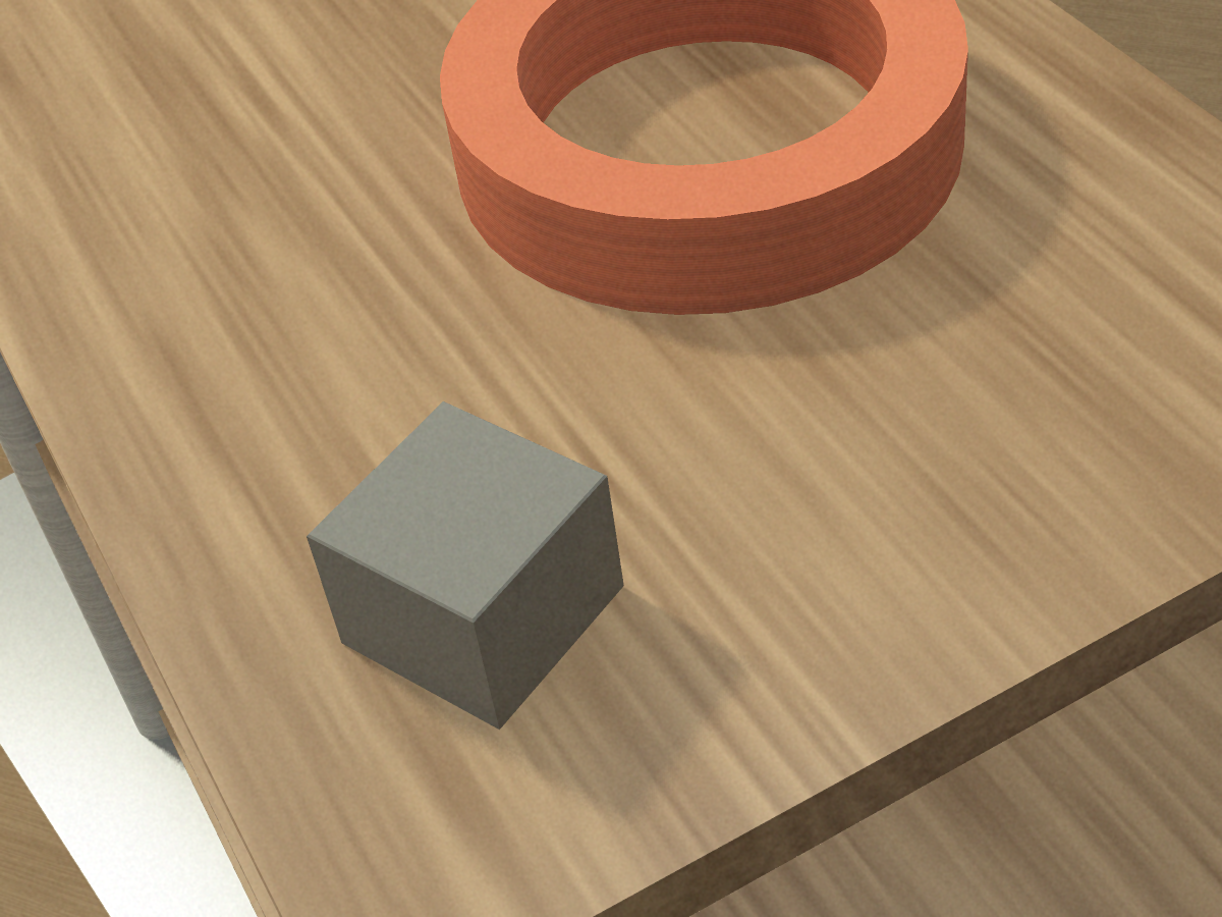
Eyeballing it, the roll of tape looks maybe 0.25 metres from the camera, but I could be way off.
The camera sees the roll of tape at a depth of 0.356 metres.
